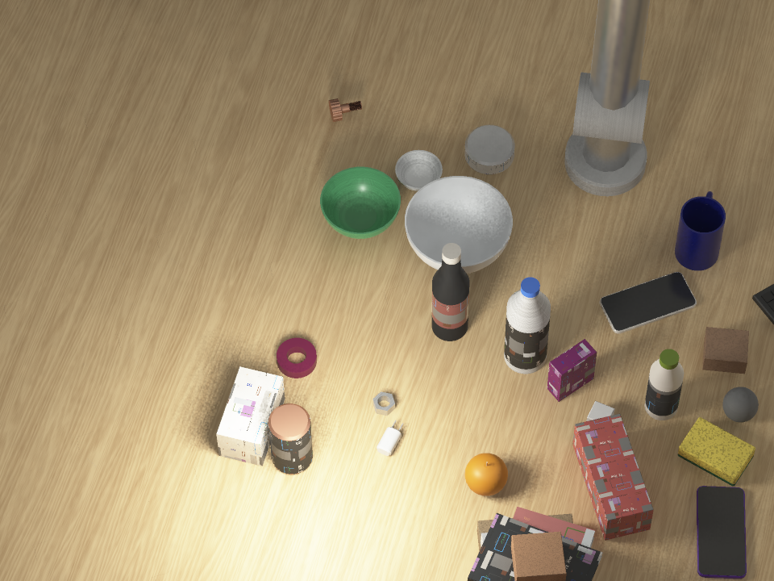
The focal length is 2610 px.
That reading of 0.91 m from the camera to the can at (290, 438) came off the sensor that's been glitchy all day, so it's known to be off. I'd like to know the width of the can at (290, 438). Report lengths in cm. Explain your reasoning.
Depth: about 408.2 cm
Endpoints: (270, 440), (311, 437)
Apparent size = sqrt((311 - 270)^2 + (440 - 437)^2) = 41 px
Physical size = depth * apparent size / focal length = 408.2 * 41 / 2610 = 6.4 cm
